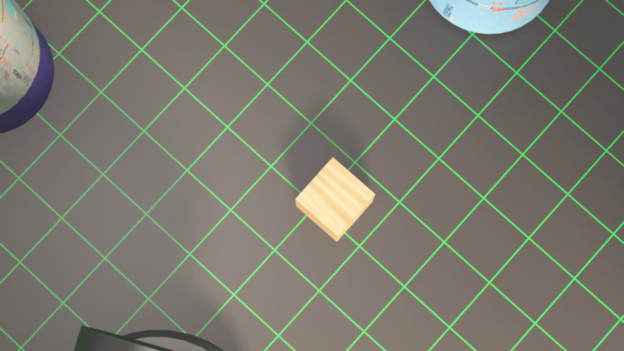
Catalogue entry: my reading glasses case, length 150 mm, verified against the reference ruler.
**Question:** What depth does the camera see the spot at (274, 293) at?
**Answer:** 720 mm

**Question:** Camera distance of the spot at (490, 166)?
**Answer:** 731 mm

